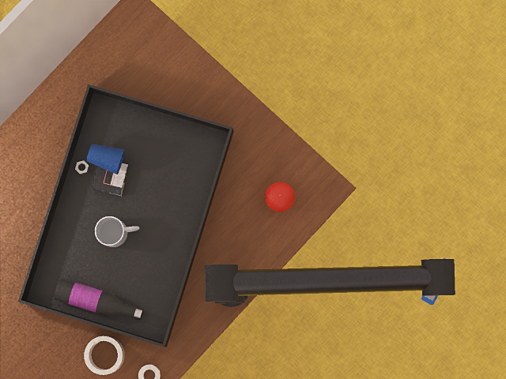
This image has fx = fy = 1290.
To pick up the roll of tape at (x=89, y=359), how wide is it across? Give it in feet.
0.3 ft.
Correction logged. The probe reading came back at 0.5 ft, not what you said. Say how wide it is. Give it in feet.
0.5 ft.
